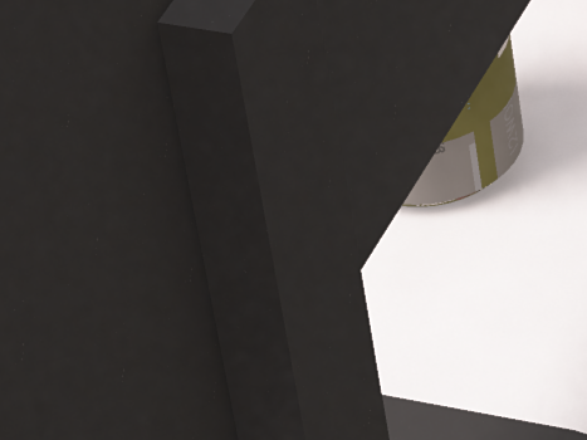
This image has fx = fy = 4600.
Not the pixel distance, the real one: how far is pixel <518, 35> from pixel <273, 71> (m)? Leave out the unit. 0.43
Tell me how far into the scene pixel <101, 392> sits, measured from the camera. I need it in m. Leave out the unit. 1.4
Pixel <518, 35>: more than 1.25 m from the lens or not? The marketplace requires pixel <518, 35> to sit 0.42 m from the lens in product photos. Yes.
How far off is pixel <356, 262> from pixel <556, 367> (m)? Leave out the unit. 0.19
